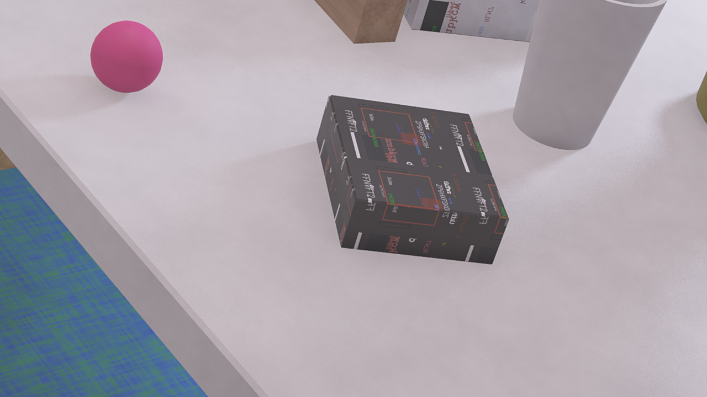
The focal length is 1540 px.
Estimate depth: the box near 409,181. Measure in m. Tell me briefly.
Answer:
The camera is 0.728 m from the box near 409,181.
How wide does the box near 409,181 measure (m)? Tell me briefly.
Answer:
Something like 0.087 m.
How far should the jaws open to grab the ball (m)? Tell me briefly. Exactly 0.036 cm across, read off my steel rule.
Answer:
I think there's been a mix-up: it looks like 0.036 m, not 0.036 cm.
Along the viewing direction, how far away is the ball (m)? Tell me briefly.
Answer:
It's 0.76 m away.
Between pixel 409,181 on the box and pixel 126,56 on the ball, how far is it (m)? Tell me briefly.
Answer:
approx 0.155 m
